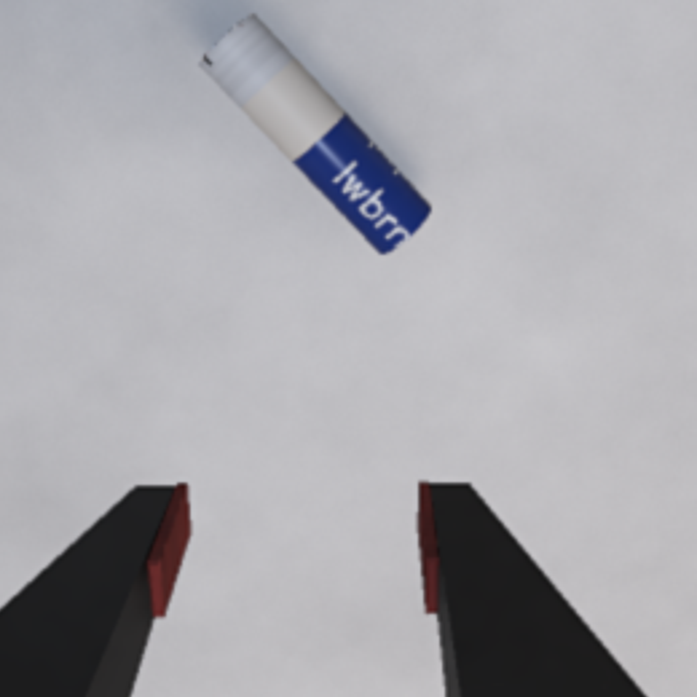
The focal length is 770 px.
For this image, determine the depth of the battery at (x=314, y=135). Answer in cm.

Approx. 17 centimetres.

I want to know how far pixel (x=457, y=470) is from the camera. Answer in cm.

Approx. 23 centimetres.

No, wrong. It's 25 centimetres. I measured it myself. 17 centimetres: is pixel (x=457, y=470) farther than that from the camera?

Yes.

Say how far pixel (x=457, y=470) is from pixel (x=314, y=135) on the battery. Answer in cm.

Approx. 12 centimetres.

